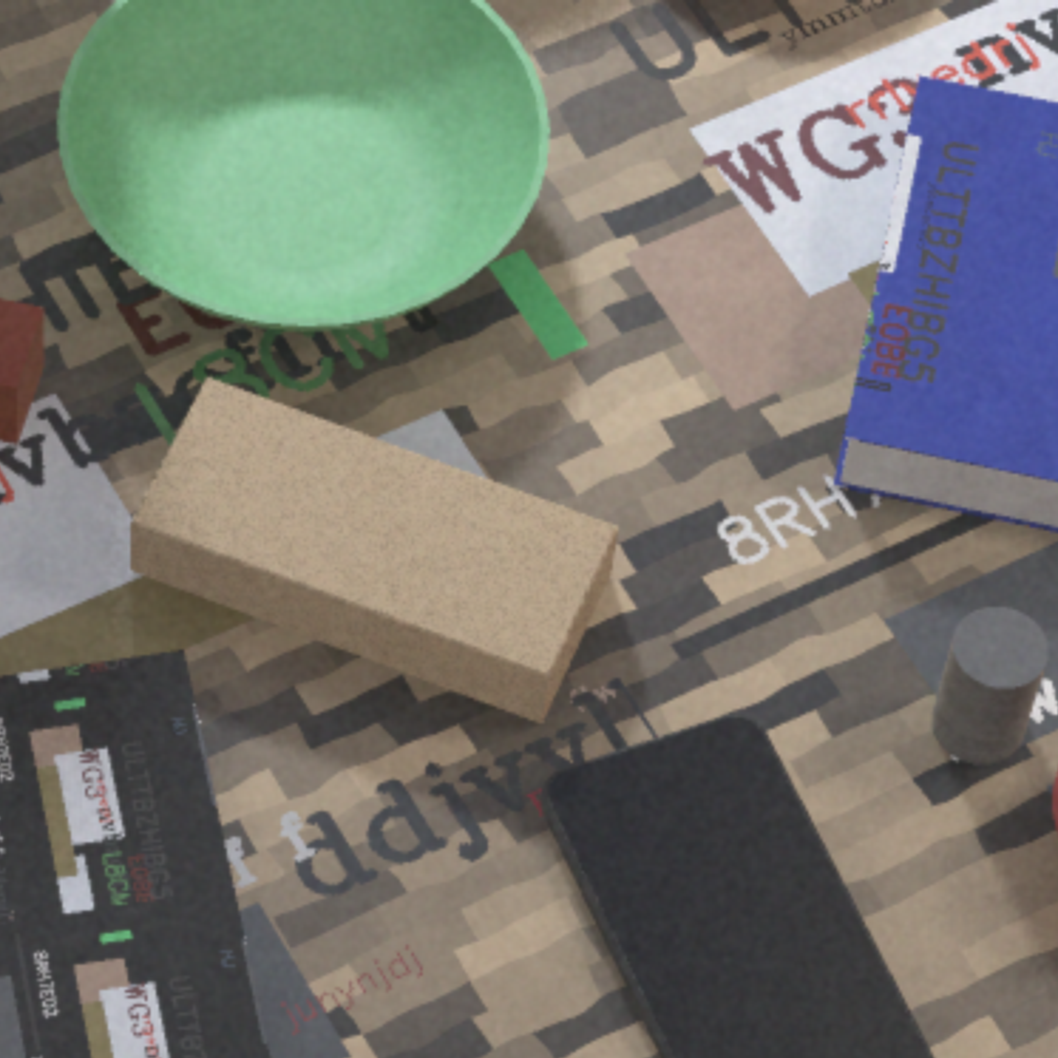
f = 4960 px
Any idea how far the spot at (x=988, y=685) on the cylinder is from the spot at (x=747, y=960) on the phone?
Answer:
0.11 meters
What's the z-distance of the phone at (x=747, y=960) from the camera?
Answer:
1.51 meters
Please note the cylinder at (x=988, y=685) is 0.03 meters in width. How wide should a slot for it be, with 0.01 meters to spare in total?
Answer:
0.04 meters
